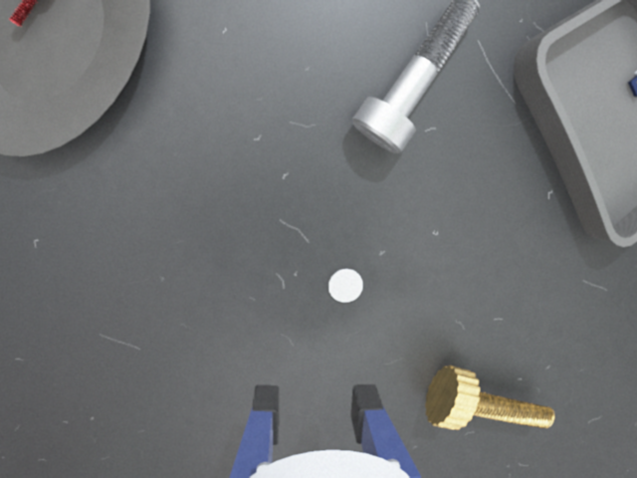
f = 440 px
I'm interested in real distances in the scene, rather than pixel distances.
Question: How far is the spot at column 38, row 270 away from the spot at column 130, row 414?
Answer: 0.111 meters

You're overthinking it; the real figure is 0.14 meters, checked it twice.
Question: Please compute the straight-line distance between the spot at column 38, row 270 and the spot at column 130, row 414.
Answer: 0.14 meters

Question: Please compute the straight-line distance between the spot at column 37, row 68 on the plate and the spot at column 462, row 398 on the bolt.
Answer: 0.394 meters

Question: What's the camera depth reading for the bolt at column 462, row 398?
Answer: 0.292 meters

